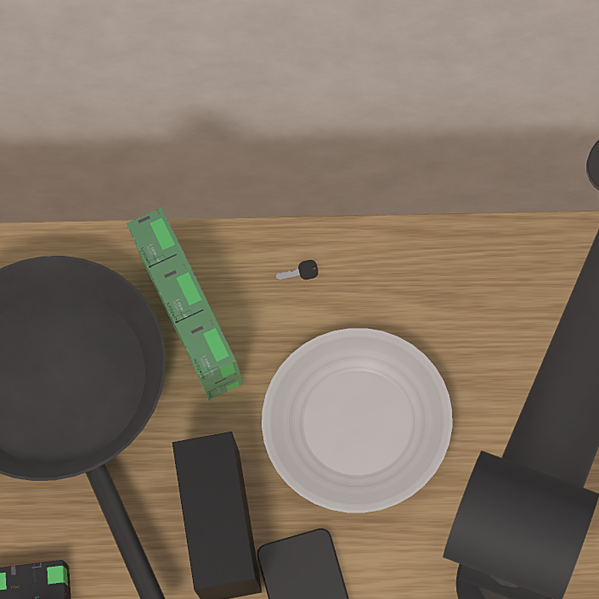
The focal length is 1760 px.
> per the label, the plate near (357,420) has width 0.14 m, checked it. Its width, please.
0.14 m
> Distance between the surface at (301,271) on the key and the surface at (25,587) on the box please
0.31 m
